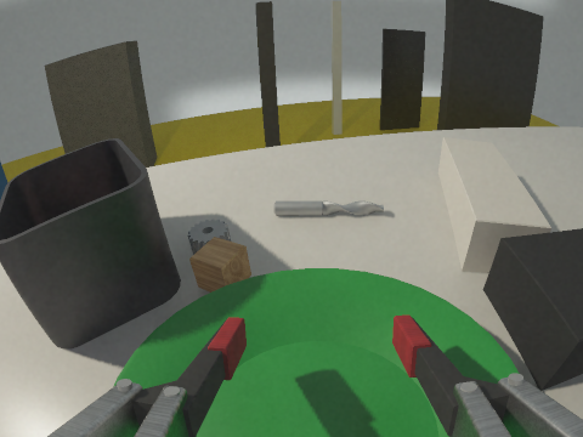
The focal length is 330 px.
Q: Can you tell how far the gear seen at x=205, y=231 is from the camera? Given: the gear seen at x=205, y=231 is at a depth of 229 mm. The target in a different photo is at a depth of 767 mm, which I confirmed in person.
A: It's 229 mm, as stated.
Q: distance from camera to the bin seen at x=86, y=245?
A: 143 mm from the camera.
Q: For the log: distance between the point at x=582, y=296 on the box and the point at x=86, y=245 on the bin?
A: I get 235 mm.
